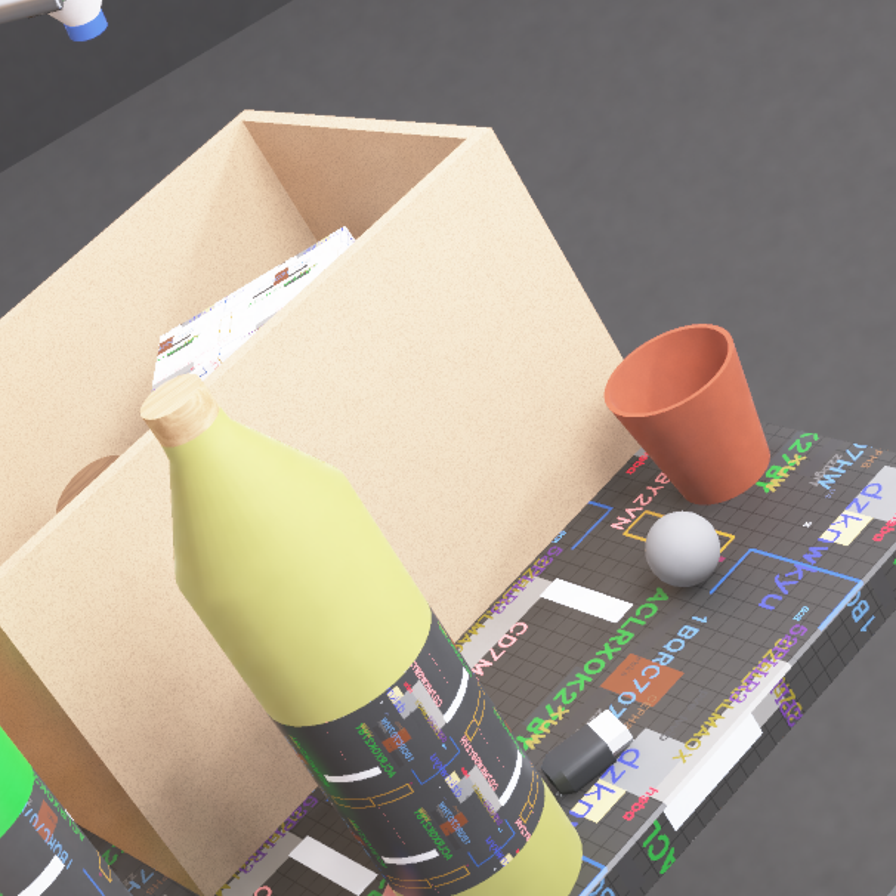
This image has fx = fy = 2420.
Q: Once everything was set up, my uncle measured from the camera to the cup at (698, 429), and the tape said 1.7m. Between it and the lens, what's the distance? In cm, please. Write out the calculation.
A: Distance from the camera = 170.0 cm (from the question)
There's nothing to calculate: the depth is 170.0 cm.
